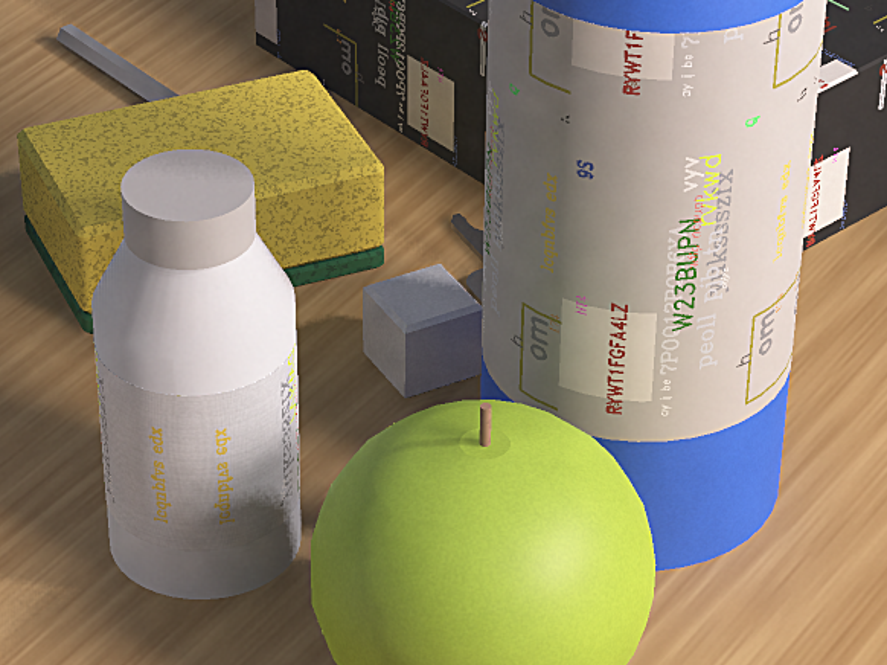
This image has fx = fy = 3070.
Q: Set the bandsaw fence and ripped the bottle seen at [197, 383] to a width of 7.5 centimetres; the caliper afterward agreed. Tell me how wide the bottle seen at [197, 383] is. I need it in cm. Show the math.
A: Physical size = 7.5 cm (your figure)
Answer: 7.5 cm
